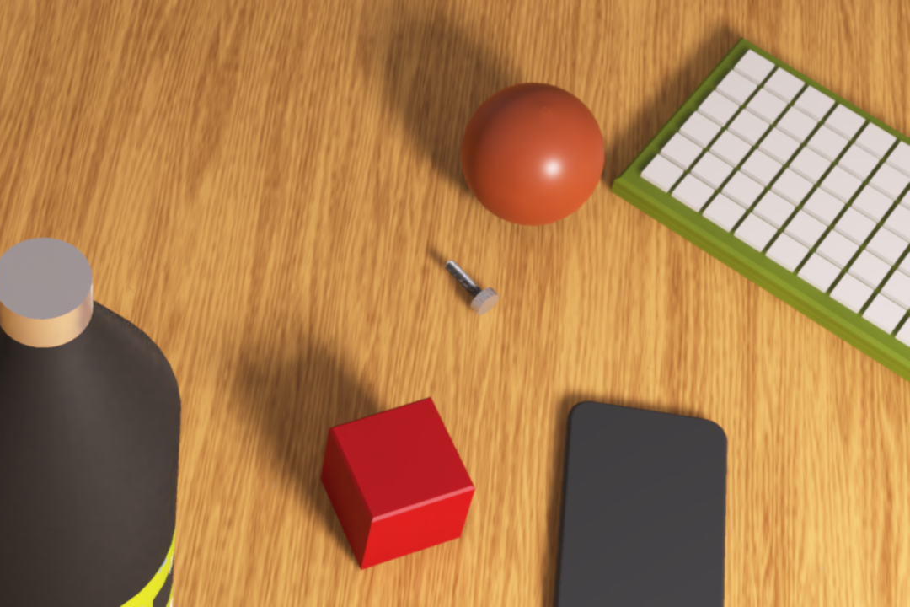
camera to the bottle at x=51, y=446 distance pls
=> 637 mm.
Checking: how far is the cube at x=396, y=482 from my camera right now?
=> 881 mm.
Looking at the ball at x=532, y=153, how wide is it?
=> 70 mm.
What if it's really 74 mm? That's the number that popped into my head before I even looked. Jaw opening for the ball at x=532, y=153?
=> 70 mm.
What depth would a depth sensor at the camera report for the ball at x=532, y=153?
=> 973 mm.
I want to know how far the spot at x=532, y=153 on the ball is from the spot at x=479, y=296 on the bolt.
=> 75 mm.
